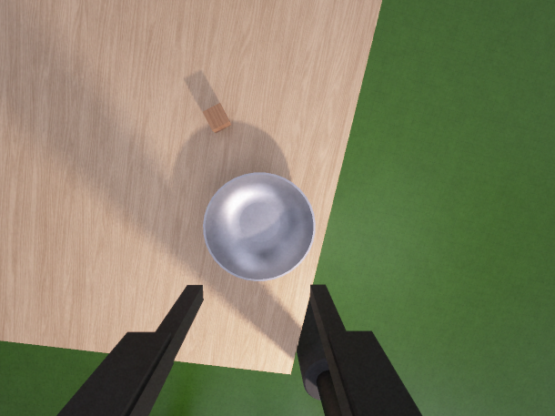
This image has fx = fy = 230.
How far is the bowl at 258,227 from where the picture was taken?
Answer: ~14.3 inches
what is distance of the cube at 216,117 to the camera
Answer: ~12.1 inches
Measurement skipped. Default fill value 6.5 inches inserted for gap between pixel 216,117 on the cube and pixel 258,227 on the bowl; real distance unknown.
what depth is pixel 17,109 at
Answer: ~12.1 inches
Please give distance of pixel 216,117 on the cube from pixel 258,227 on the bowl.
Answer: ~6.8 inches
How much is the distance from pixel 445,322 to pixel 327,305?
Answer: ~66 inches
